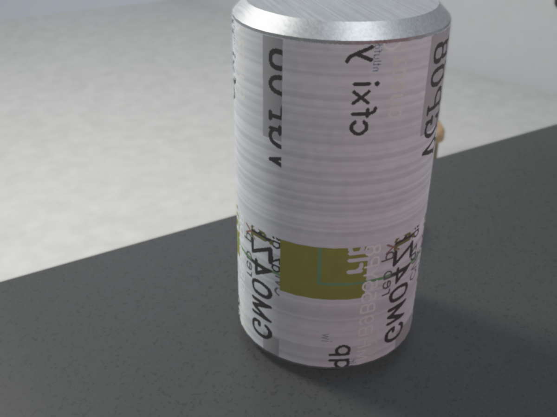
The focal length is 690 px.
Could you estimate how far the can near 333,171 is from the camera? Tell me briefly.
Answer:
The range from the camera to the can near 333,171 is 19.9 centimeters.
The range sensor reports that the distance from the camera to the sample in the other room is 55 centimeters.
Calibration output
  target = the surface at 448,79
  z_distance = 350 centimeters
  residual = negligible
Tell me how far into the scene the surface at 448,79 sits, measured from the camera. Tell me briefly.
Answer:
The distance from the camera to the surface at 448,79 is 350 centimeters.
